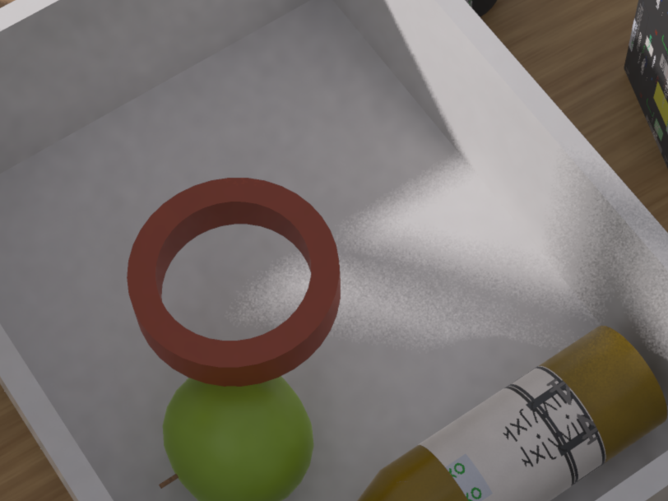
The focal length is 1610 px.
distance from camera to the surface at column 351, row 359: 0.87 m
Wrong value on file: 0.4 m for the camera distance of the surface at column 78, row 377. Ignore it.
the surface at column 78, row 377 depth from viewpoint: 0.87 m
